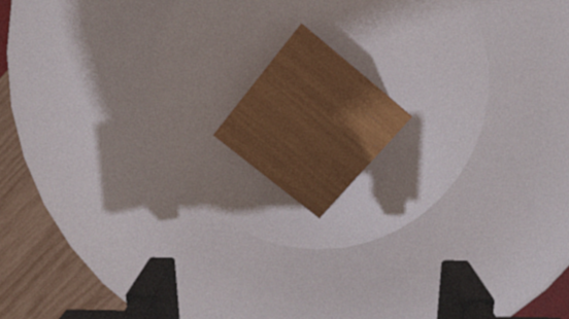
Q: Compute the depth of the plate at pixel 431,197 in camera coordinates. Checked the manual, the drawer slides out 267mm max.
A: It's about 220mm away.
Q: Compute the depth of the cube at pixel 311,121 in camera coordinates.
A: Maybe 164mm.
